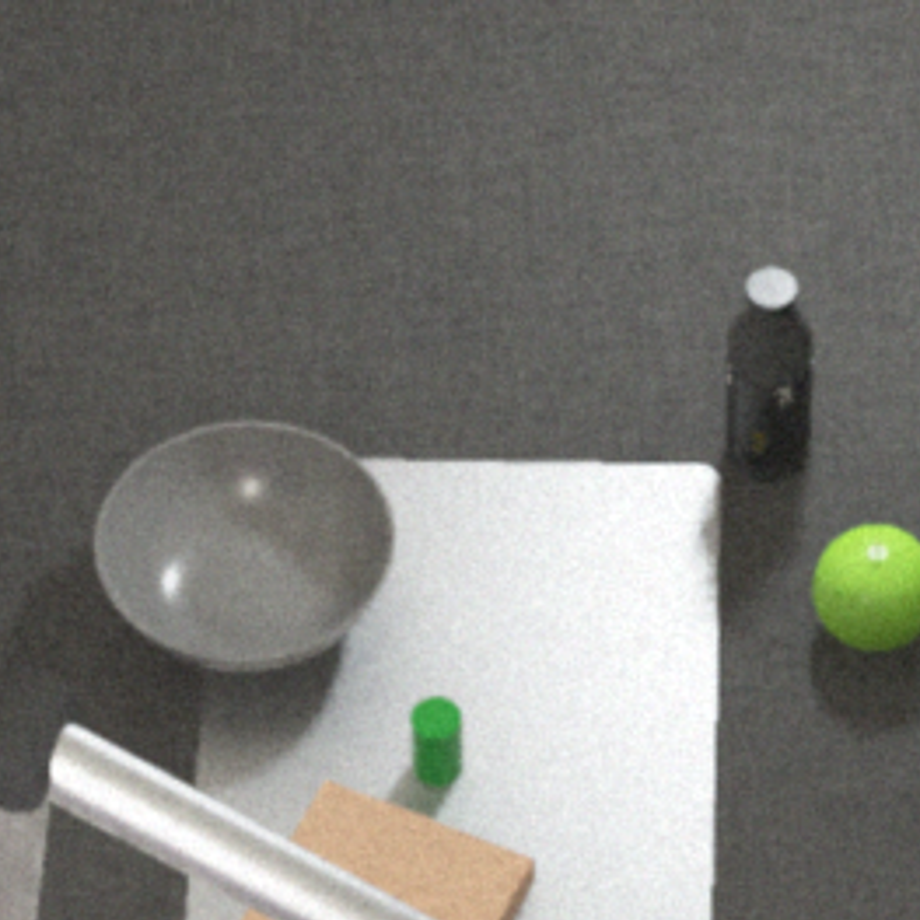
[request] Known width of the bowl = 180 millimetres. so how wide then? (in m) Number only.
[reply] 0.18
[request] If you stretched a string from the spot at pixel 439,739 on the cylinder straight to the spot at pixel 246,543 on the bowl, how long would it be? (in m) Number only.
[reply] 0.22
